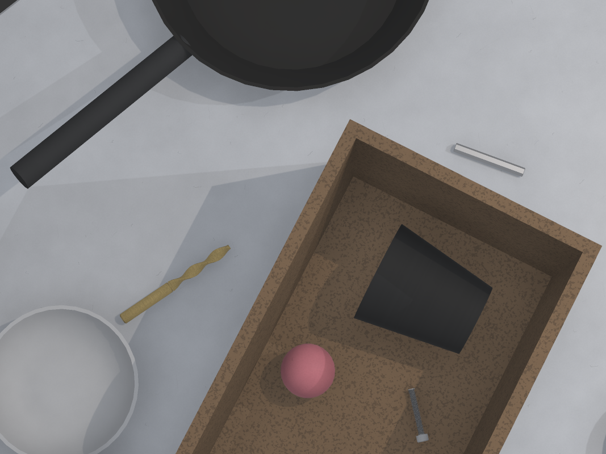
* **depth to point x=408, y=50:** 1.36 m
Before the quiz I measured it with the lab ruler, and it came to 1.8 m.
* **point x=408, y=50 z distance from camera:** 1.8 m
